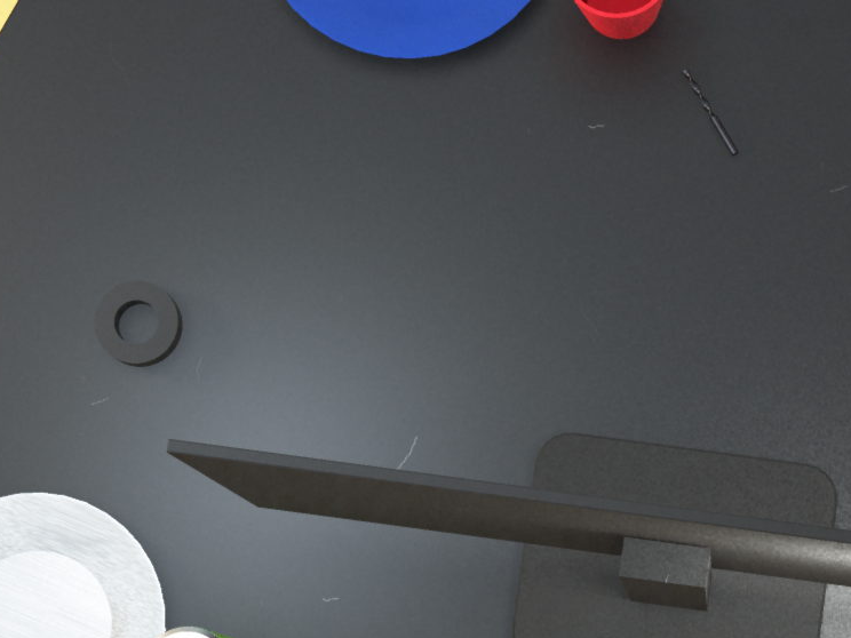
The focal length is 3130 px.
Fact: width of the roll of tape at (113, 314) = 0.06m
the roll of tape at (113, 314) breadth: 0.06m
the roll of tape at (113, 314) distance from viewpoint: 2.14m
